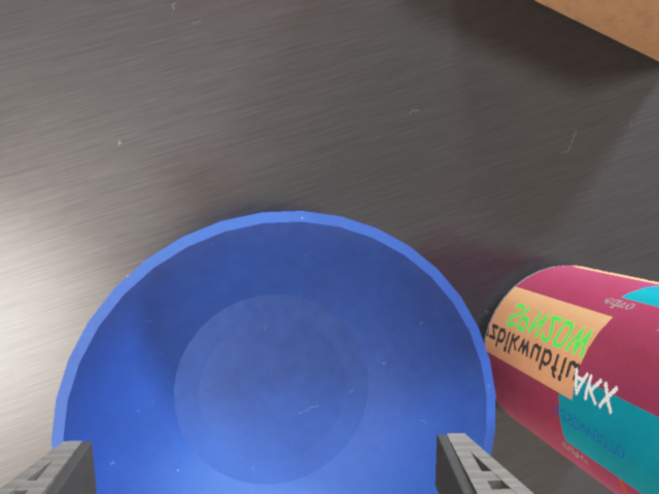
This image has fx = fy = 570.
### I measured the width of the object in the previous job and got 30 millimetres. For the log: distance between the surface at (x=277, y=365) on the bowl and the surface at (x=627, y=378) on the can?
110 millimetres

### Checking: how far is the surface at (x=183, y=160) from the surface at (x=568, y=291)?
137 millimetres

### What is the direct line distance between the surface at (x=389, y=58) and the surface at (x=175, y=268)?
107 millimetres

